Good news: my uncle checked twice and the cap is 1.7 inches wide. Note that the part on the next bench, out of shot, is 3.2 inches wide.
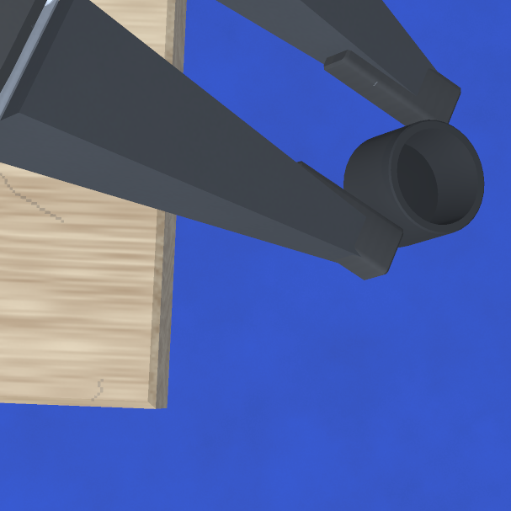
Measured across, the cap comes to 1.7 inches.
